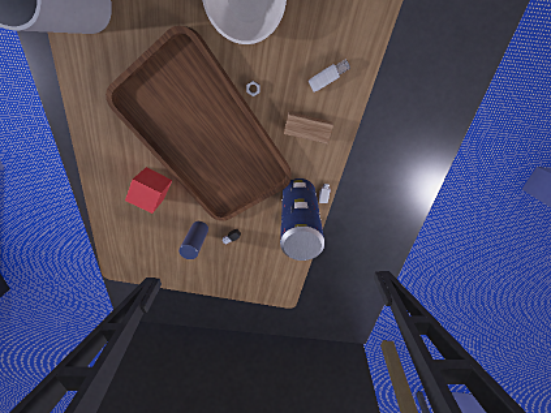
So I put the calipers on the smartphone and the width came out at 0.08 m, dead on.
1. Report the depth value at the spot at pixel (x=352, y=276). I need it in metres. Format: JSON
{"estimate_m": 0.524}
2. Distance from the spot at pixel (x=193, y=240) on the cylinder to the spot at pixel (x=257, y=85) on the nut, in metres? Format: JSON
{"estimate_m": 0.252}
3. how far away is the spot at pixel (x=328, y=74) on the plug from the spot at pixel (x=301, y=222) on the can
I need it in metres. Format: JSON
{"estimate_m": 0.185}
